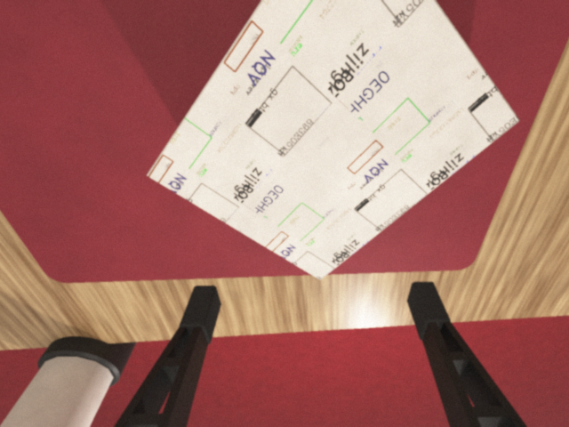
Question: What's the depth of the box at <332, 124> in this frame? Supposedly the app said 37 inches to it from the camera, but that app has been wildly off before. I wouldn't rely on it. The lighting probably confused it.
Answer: 6.1 inches

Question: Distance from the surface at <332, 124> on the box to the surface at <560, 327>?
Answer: 80 inches

